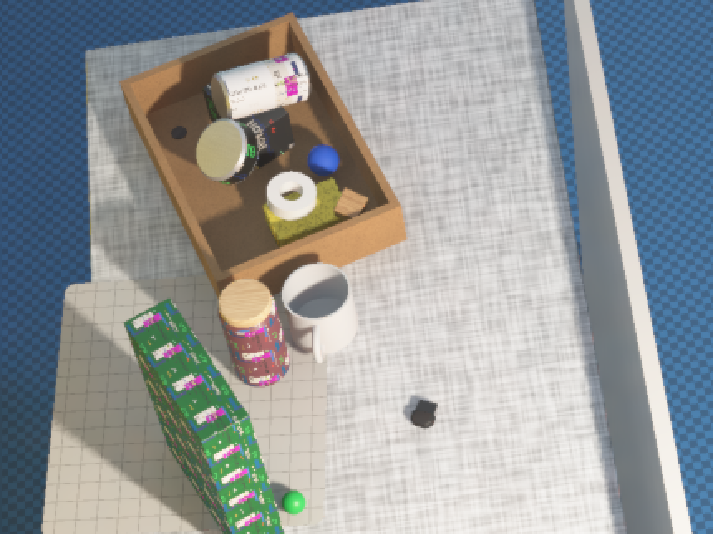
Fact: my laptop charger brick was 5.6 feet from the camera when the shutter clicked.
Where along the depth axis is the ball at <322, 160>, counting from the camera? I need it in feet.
10
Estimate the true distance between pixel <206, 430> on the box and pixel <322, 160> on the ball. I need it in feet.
2
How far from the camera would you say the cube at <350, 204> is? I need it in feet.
10
